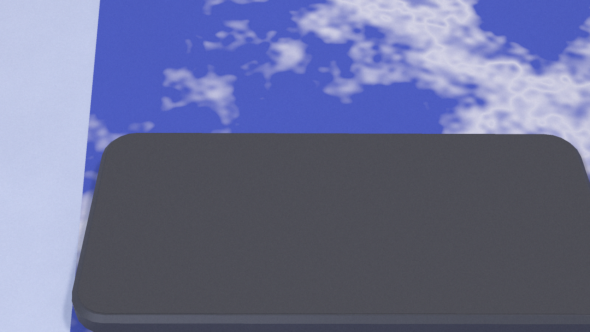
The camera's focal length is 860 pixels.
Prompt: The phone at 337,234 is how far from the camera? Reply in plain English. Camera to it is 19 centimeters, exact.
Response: The phone at 337,234 is at a depth of 19 centimeters.

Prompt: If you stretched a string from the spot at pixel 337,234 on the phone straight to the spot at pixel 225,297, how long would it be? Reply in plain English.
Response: Taking depth into account, the spot at pixel 337,234 on the phone and the spot at pixel 225,297 are 2.9 centimeters apart.

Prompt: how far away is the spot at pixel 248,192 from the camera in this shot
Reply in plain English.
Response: The range from the camera to the spot at pixel 248,192 is 19.9 centimeters.

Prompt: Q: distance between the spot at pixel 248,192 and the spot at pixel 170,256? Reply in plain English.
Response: The spot at pixel 248,192 and the spot at pixel 170,256 are 2.5 centimeters apart.

